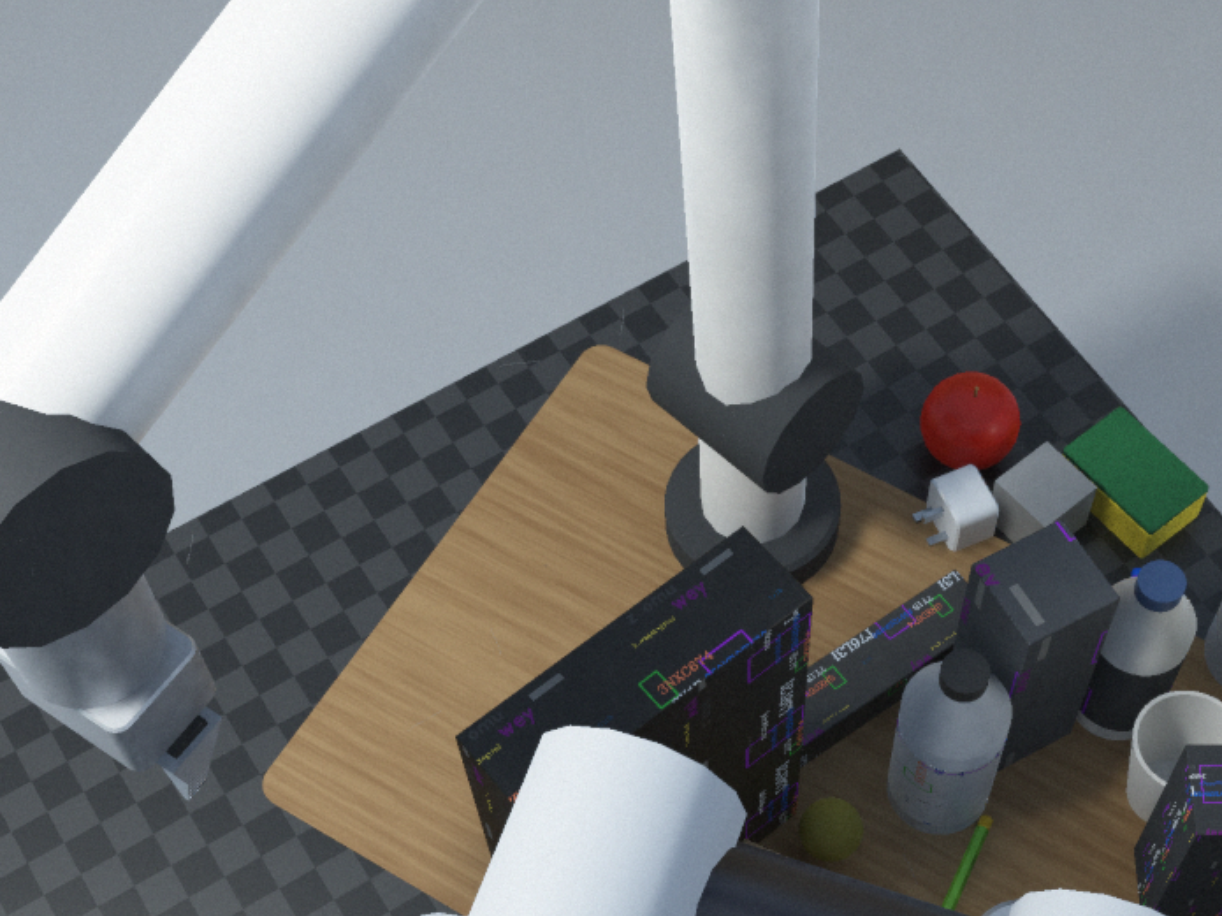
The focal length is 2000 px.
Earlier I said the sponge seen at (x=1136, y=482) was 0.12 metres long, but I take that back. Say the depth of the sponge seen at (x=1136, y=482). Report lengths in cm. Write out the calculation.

Real size: about 9.8 cm
Edges: (1081, 434), (1181, 528)
Size in the image = sqrt((1181 - 1081)^2 + (528 - 434)^2) = 137 px
Distance = focal length * real size / size in the image = 2000 * 9.8 / 137 = 143.1 cm
